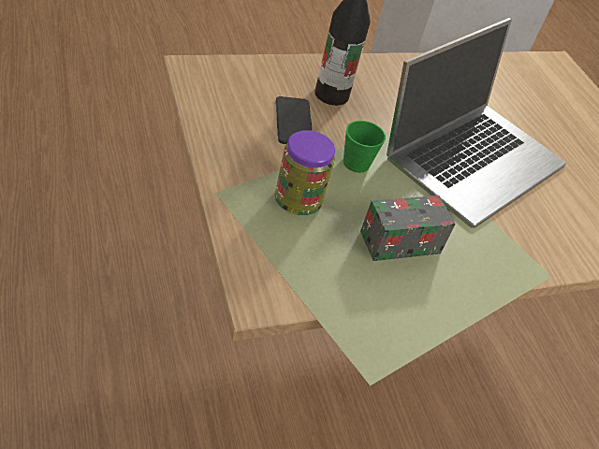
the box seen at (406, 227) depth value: 1114 mm.
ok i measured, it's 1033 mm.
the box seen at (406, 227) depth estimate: 1033 mm.
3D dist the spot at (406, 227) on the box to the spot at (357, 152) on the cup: 198 mm.
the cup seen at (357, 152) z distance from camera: 1171 mm.
